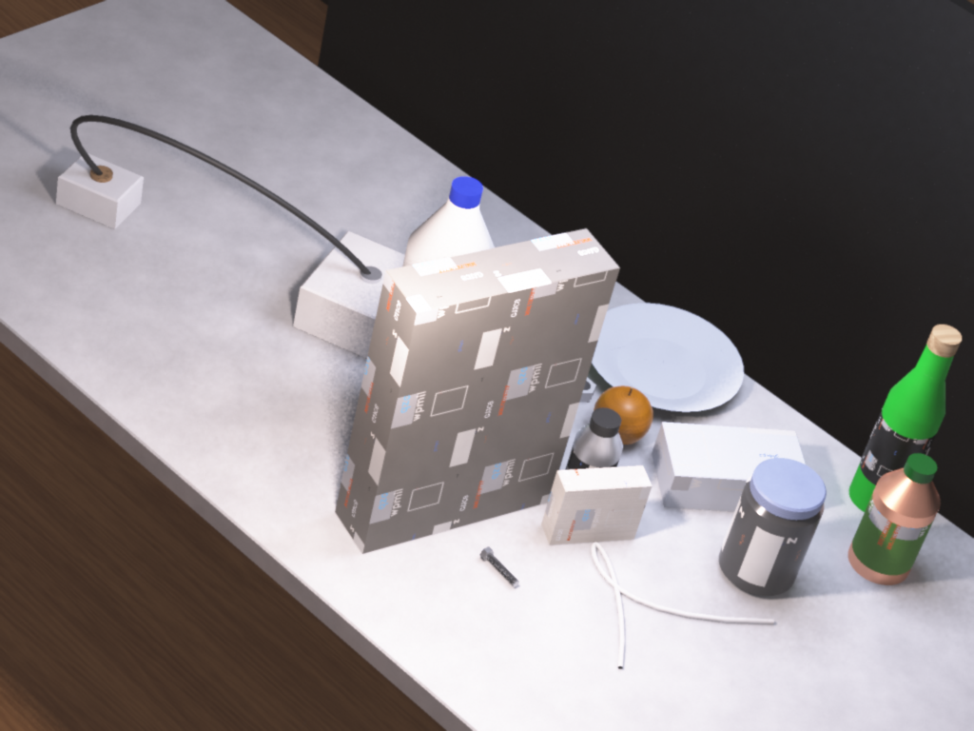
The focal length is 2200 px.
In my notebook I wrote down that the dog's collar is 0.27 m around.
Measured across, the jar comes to 0.08 m.
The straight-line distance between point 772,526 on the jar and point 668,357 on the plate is 0.36 m.
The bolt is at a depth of 2.13 m.
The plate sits 2.43 m from the camera.
